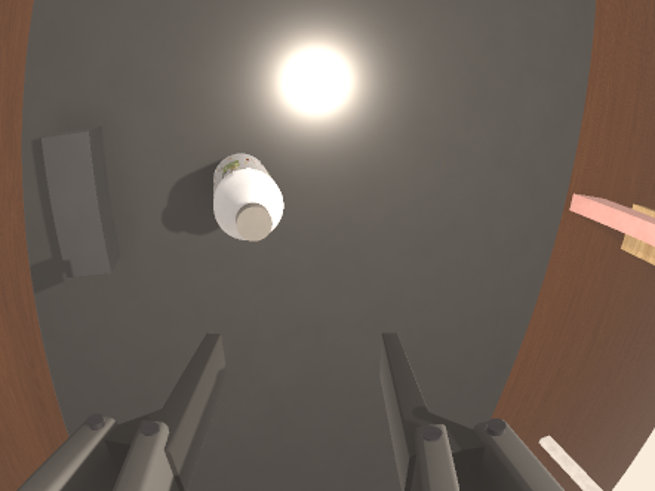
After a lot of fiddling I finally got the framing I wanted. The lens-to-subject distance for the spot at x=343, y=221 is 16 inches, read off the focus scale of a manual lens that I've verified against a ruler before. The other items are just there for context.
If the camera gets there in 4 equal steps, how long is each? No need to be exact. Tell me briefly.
That comes to 4 inches.
